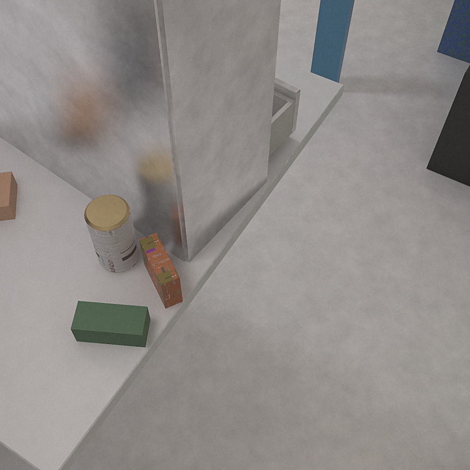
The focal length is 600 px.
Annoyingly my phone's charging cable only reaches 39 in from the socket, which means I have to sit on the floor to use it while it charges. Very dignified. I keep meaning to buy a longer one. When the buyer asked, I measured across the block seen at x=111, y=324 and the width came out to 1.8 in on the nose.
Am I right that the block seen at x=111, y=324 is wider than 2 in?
no
